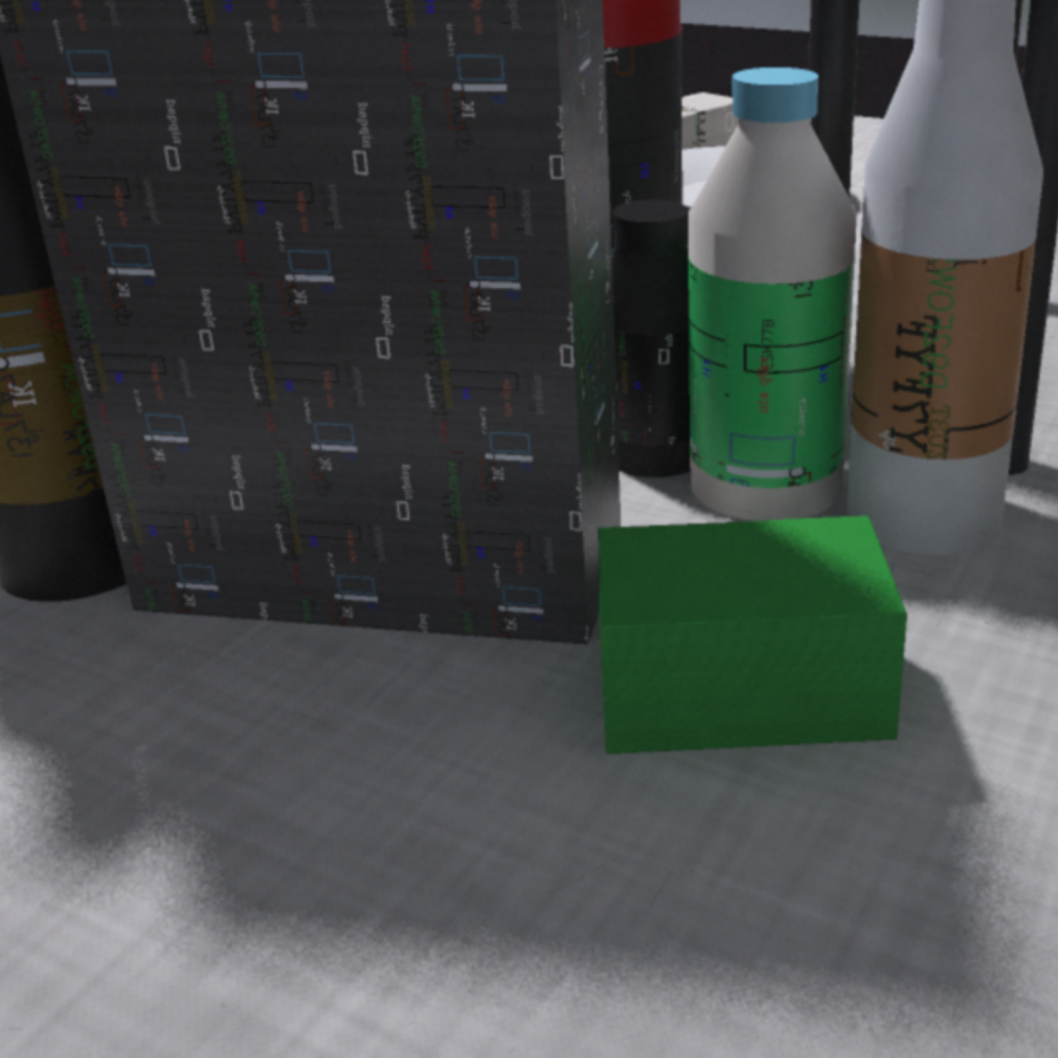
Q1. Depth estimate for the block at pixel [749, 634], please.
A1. Maybe 364 mm.

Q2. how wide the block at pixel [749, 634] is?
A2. 86 mm wide.

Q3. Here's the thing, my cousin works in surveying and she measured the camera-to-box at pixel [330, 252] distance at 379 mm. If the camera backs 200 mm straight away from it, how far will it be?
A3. That would be 579 mm.

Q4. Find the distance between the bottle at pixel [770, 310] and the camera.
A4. The camera is 461 mm from the bottle at pixel [770, 310].

